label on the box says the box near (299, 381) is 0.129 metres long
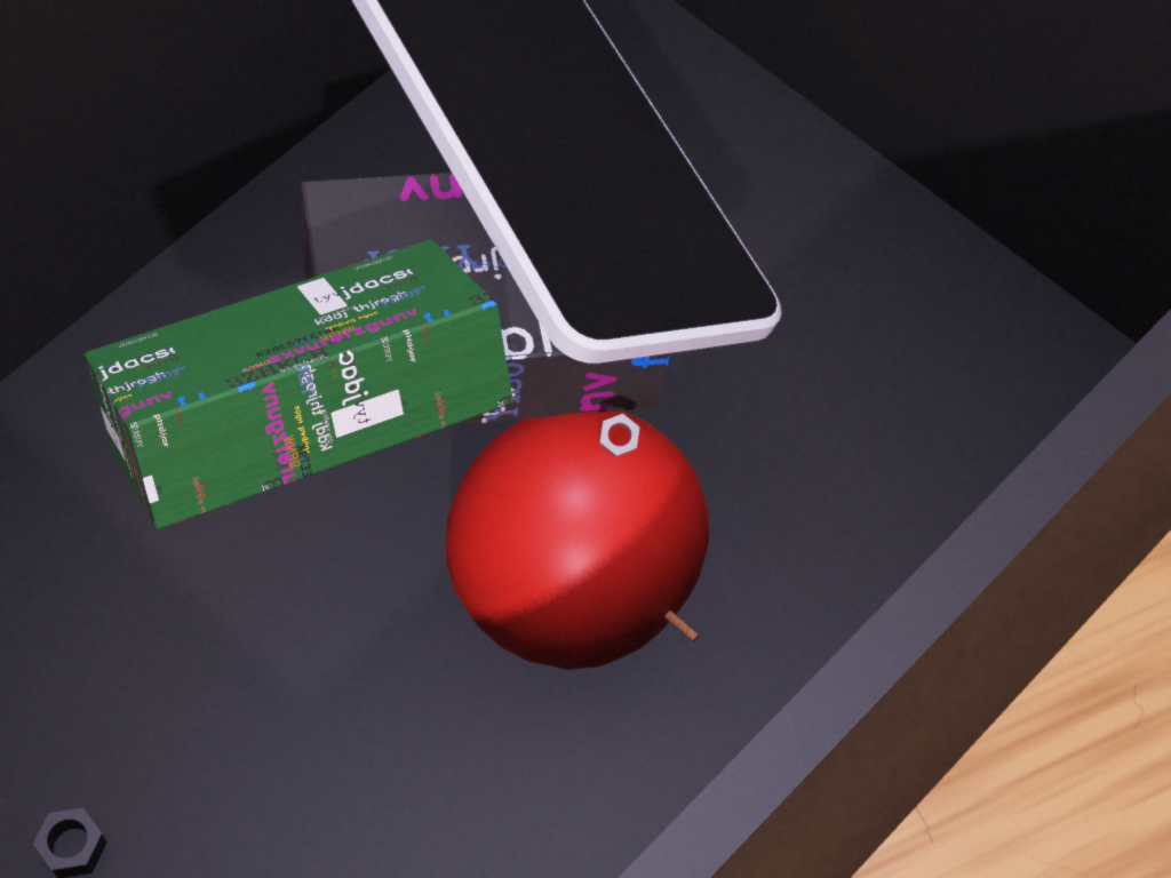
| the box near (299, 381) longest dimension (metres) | 0.129 |
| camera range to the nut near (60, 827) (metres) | 0.789 |
